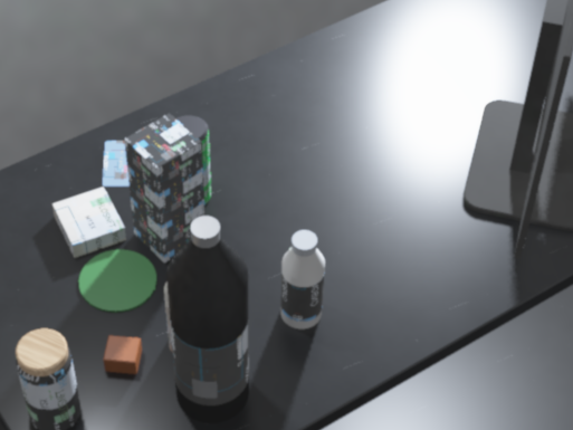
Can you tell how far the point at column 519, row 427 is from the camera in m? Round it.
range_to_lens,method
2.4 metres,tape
2.4
